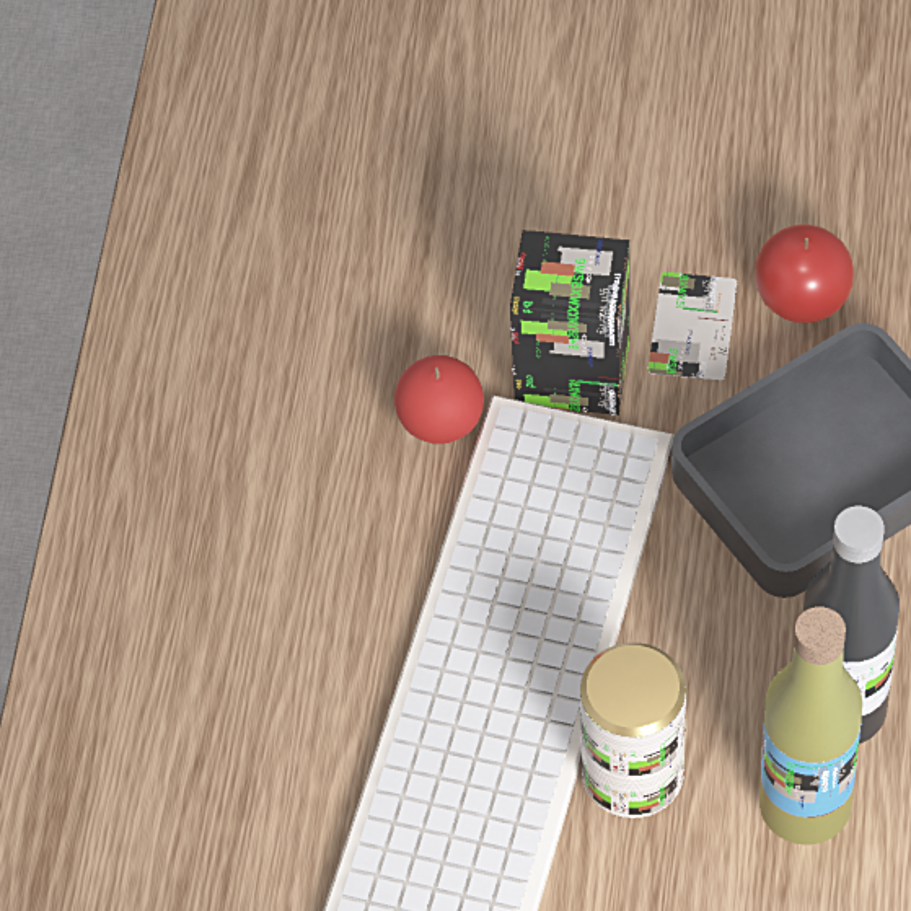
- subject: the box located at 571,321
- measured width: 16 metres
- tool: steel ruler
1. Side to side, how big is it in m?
Roughly 0.08 metres. The 16 metres figure must have the wrong number or unit.
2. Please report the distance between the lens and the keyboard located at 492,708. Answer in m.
roughly 2.45 metres
